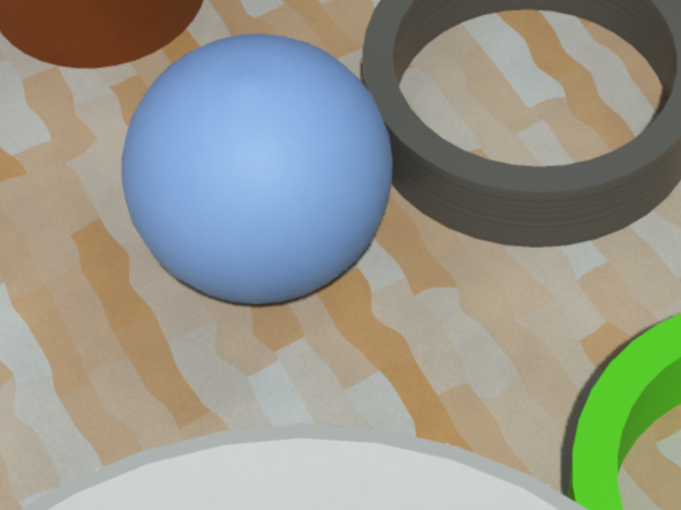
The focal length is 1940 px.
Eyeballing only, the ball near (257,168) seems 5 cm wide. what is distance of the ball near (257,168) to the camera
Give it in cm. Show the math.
Real span ≈ 6.5 cm
Edges: (137, 108), (377, 228)
Apparent span = √((377 - 137)² + (228 - 108)²) = 268 px
Distance = focal length × real span / apparent span = 1940 × 6.5 / 268 = 47.1 cm
